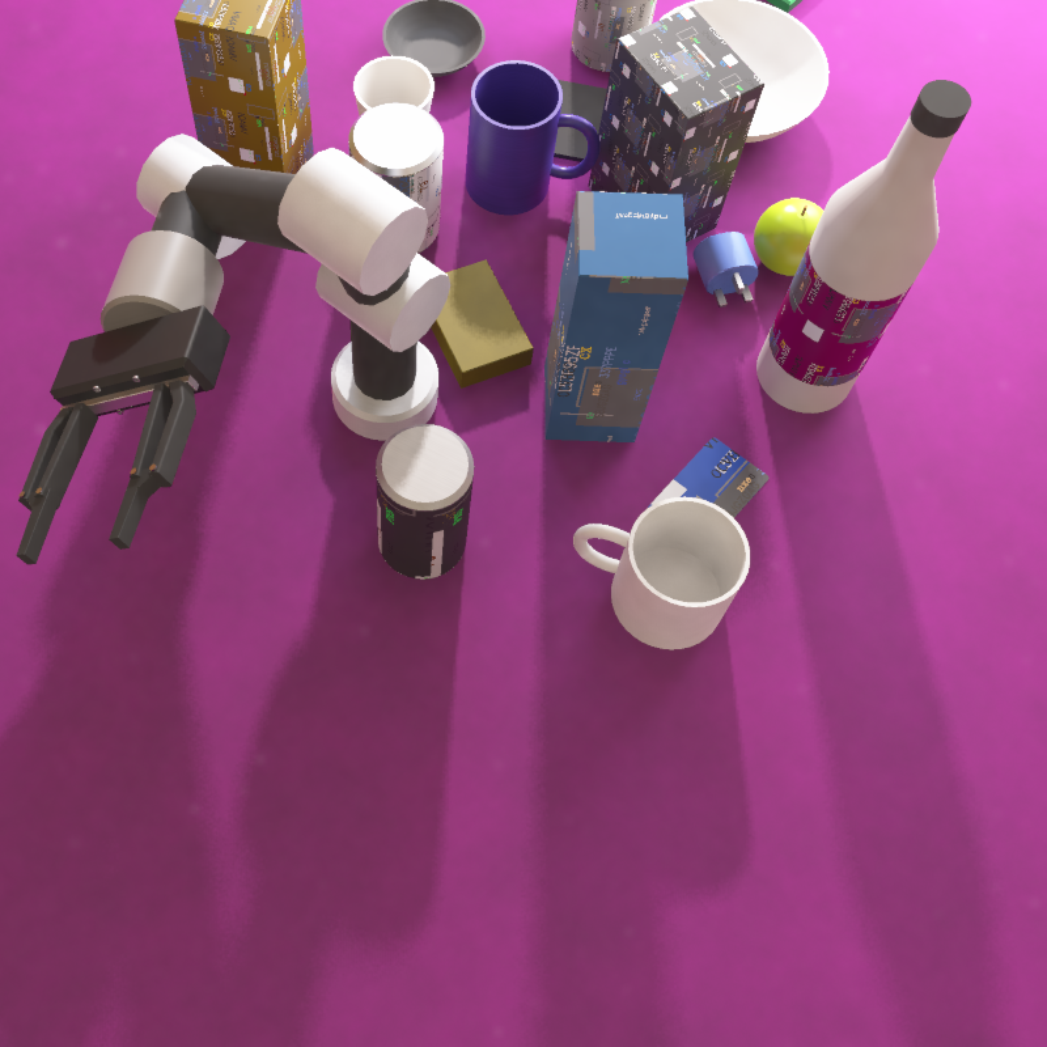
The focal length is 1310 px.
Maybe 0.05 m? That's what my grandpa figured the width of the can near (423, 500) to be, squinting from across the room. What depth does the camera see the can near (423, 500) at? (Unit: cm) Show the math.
True size ≈ 6.2 cm
Opposite edges: (377, 501), (470, 501)
Size in pixels = 470 - 377 = 93 px
Distance = focal length × true size / size in pixels = 1310 × 6.2 / 93 = 87.3 cm
